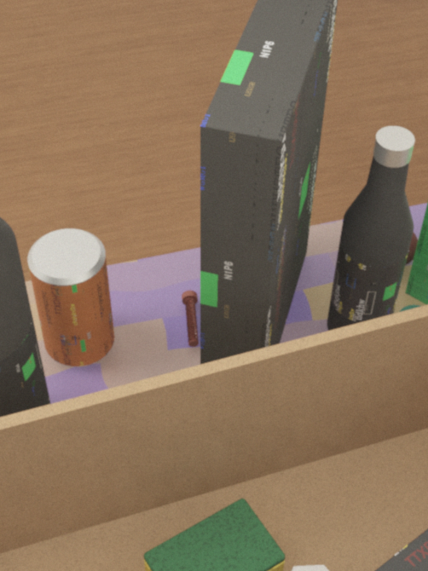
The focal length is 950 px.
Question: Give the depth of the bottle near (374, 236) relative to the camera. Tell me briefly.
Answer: 784 mm or so.

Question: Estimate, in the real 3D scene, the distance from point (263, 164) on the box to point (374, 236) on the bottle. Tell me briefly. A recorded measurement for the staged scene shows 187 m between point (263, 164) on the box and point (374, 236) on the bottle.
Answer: About 187 mm, going by the photo. Is 187 m a typo?

